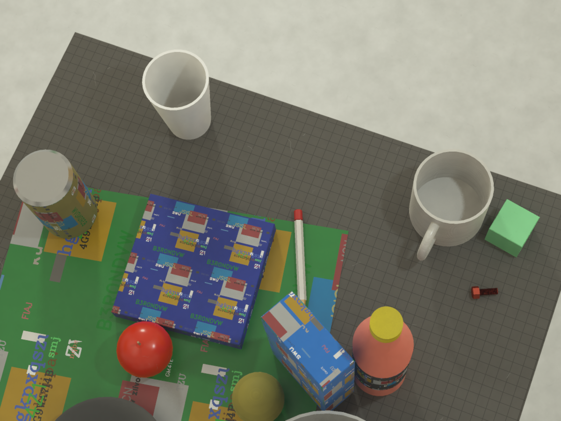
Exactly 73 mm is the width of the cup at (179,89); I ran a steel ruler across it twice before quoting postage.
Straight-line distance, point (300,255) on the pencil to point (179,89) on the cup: 248 mm.
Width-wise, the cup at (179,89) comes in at 73 mm.
